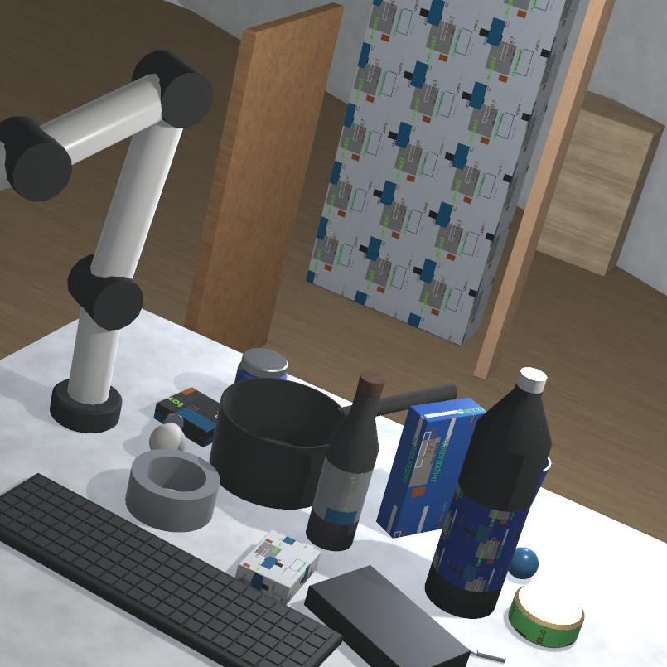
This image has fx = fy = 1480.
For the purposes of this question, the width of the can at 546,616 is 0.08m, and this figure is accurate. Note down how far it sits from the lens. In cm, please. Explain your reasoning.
Physical size ≈ 8.0 cm (given)
Edge pixels: (512, 602), (580, 629)
Size in pixels = √((580 - 512)² + (629 - 602)²) = 73 px
Distance from the camera = focal length · physical size / size in pixels = 1480 · 8.0 / 73 = 162.2 cm
